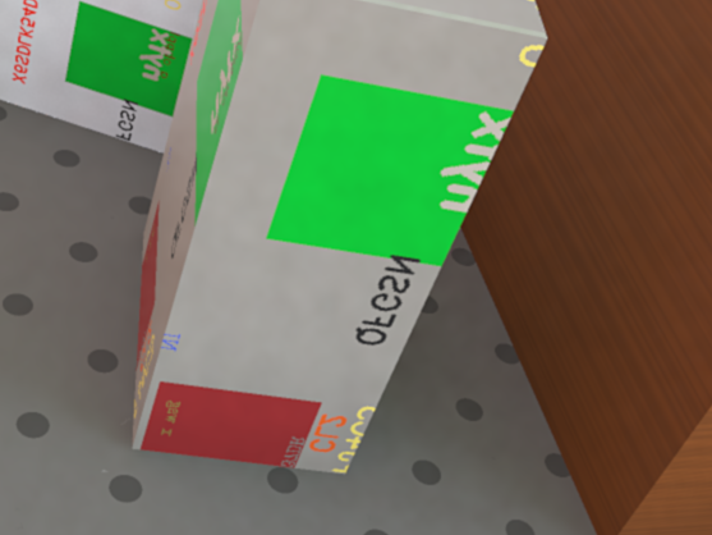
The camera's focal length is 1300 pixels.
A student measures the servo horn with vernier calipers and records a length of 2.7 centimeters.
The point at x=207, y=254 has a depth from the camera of 33.4 centimeters.
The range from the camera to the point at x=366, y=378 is 37.3 centimeters.
